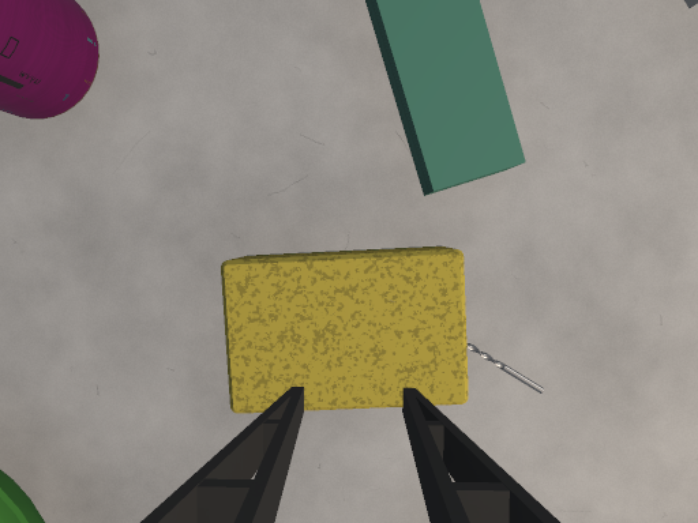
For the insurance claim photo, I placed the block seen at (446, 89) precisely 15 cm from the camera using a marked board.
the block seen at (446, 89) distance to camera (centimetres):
15
